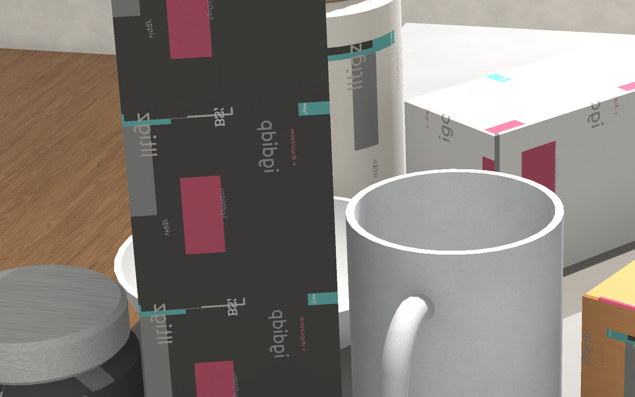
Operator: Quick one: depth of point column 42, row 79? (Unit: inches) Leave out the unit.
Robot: 144
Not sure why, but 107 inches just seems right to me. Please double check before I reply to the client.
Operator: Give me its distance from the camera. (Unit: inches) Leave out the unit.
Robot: 144
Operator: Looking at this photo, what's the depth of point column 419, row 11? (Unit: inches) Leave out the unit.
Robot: 140
